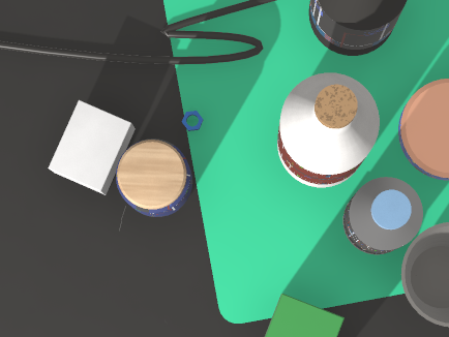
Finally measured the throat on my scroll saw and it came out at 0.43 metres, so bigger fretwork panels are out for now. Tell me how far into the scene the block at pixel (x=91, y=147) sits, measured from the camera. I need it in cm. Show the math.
Physical span ≈ 5.1 cm
Edge pixels: (64, 134), (119, 159)
Span in pixels = √((119 − 64)² + (159 − 134)²) = 60 px
Focal length ≈ 1910 px
Distance = focal length × physical span / span in pixels = 1910 × 5.1 / 60 = 162.3 cm
